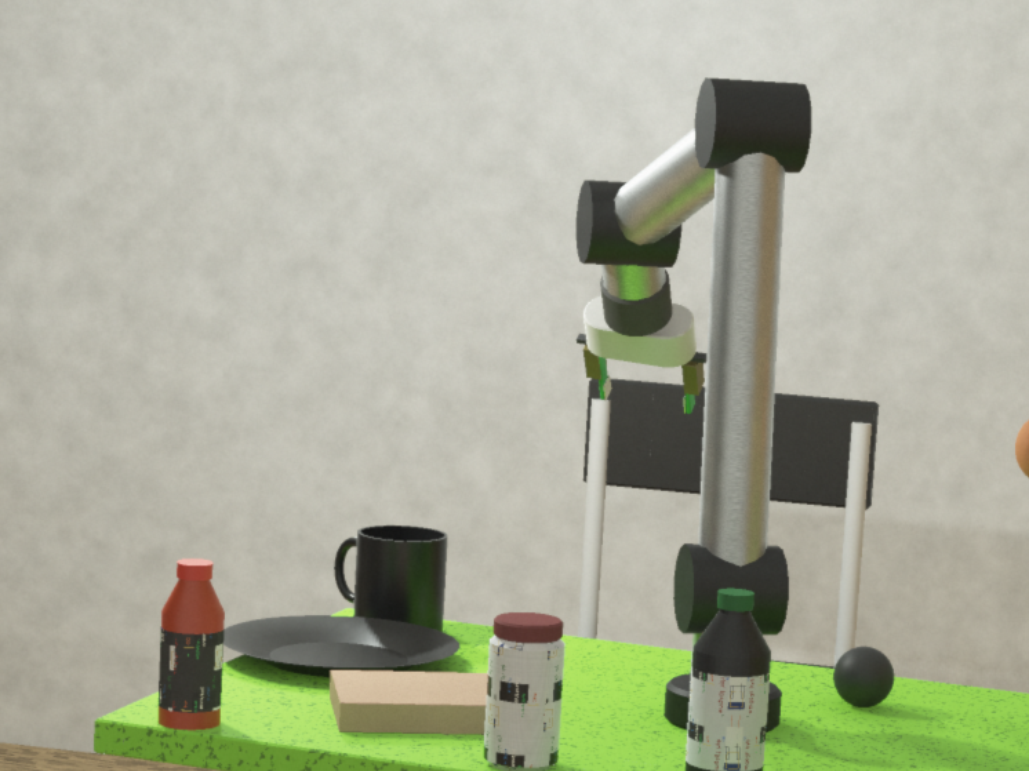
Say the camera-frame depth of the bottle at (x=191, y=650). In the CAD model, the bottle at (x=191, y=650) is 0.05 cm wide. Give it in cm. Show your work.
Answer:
0.05 cm can't be right, so I'll go by the picture.
Real size: about 5.2 cm
Edge pixels: (160, 643), (222, 645)
Apparent size = sqrt((222 - 160)^2 + (645 - 643)^2) = 62 px
Focal length: about 3010 px
Depth = focal length * real size / apparent size = 3010 * 5.2 / 62 = 252.5 cm
